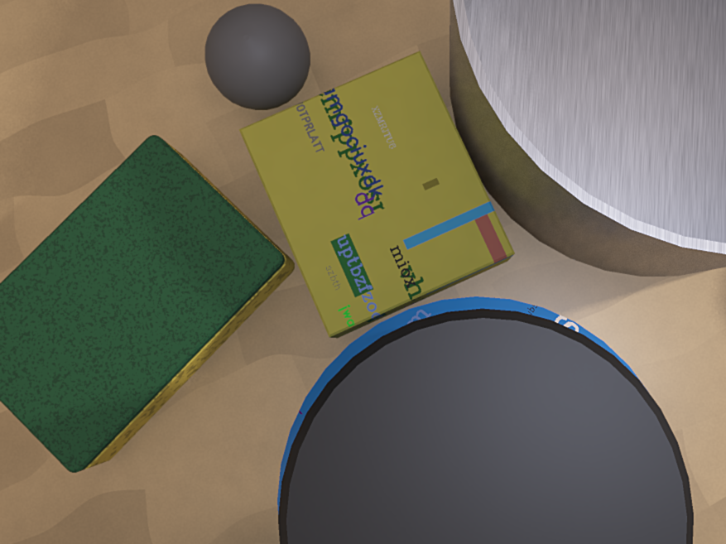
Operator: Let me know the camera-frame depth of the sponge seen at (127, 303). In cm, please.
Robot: 28
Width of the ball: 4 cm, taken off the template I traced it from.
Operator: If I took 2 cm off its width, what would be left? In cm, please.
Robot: 2
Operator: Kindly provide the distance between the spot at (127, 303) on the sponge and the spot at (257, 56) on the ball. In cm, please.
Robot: 10
